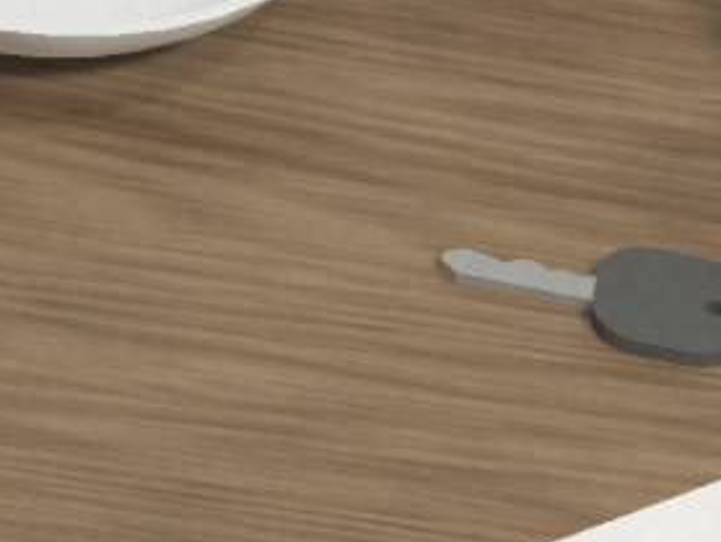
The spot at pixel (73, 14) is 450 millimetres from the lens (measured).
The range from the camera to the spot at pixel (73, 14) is 450 millimetres.
